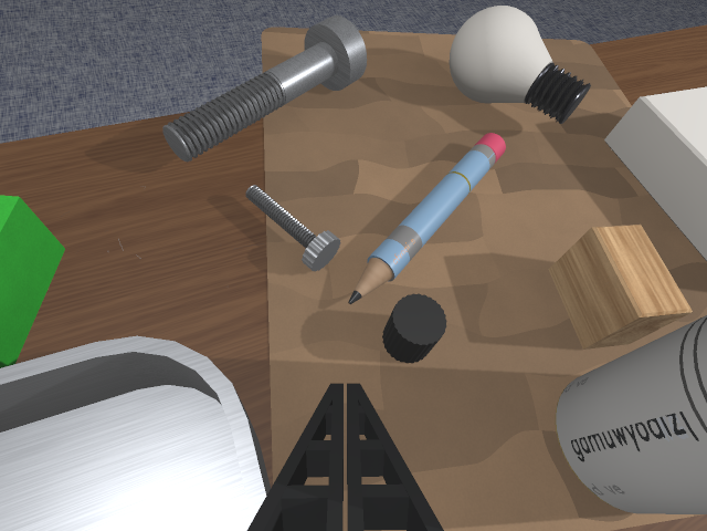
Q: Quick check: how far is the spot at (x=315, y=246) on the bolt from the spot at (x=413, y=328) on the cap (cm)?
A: 5.6 centimeters.
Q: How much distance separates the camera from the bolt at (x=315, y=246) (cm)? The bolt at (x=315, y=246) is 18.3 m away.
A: About 18.3 centimeters, going by the photo. Is 18.3 m a typo?
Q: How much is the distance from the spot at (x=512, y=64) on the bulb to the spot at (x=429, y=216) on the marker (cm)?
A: 11 centimeters.
